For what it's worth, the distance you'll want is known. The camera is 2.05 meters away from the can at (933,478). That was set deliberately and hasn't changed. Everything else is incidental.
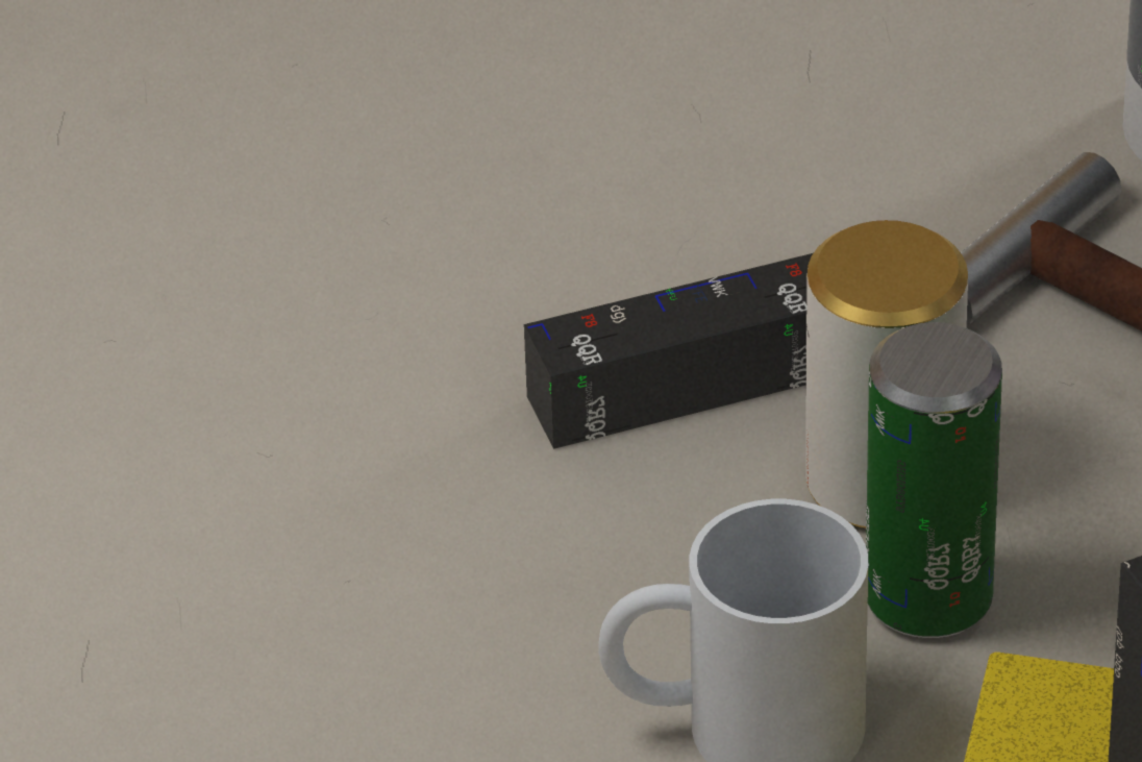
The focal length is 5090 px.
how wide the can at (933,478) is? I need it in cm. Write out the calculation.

Distance from the camera = 205.0 cm (given)
Edge pixels: (866, 478), (998, 482)
Apparent span = √((998 − 866)² + (482 − 478)²) = 132 px
Physical span = distance from the camera × apparent span / focal length = 205.0 × 132 / 5090 = 5.3 cm
